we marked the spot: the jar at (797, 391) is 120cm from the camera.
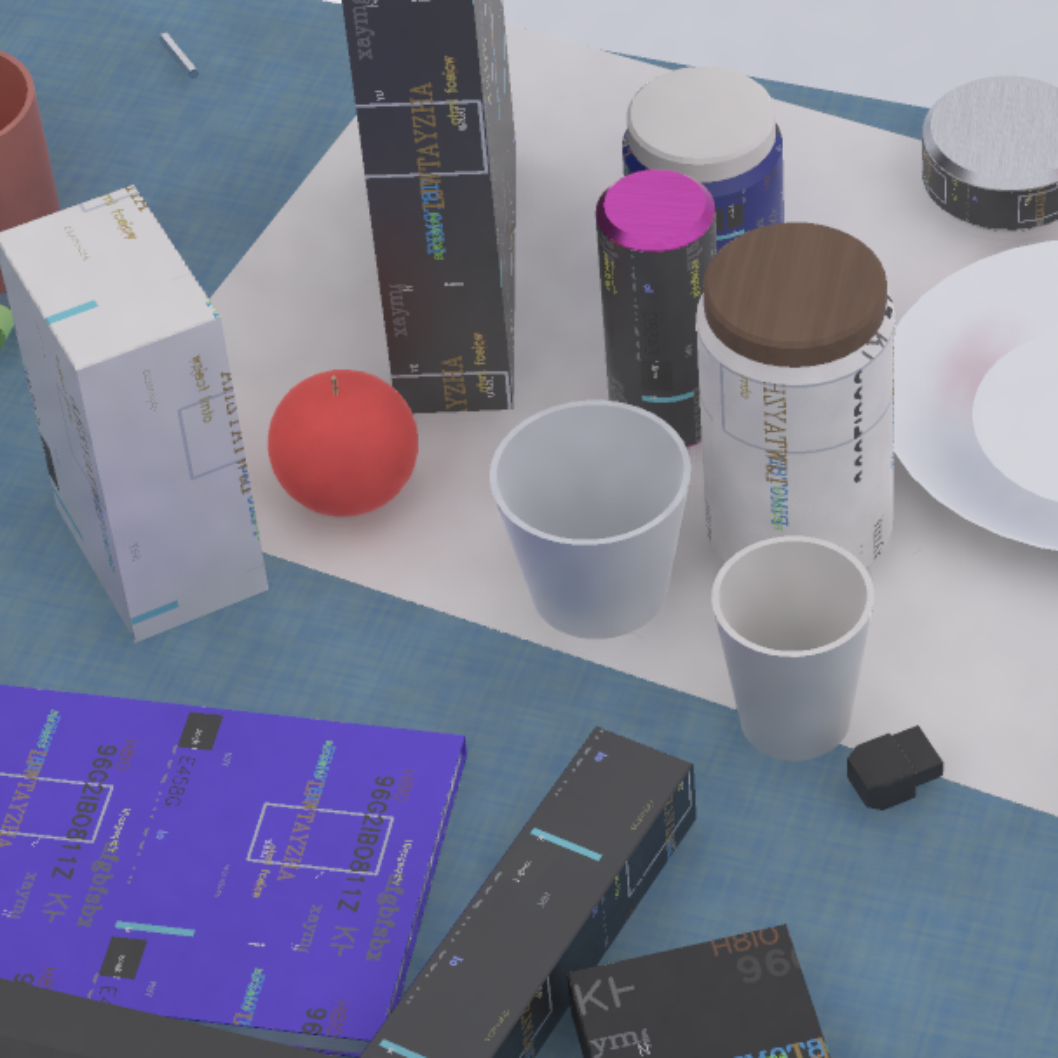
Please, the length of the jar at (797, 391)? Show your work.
Depth ≈ 120.0 cm, as given
Edges: (794, 222), (794, 535)
Span in pixels = 535 - 222 = 313 px
Focal length ≈ 3700 px
Real span = depth · span in pixels / focal length = 120.0 · 313 / 3700 = 10.2 cm
